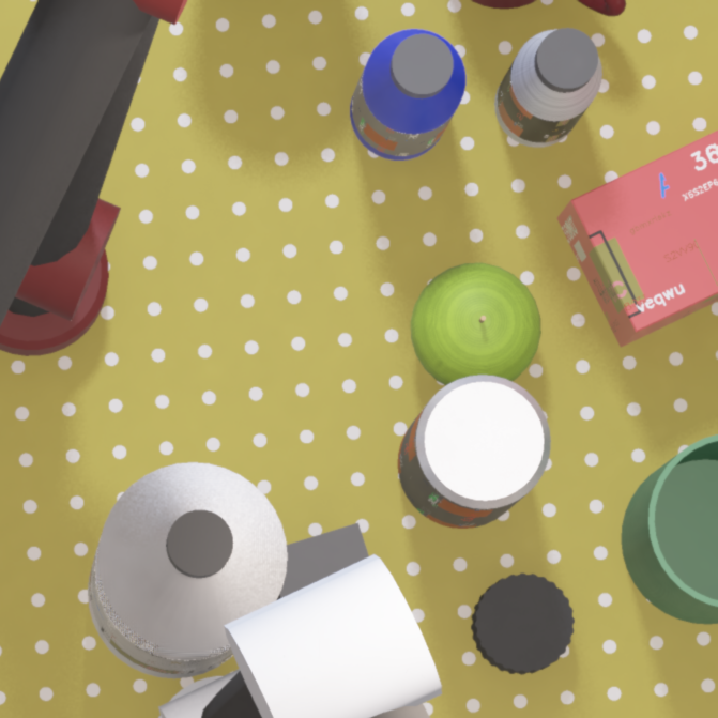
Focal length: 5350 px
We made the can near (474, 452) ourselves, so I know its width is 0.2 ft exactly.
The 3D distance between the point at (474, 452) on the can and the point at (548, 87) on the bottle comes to 0.6 ft.
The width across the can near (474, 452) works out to 0.2 ft.
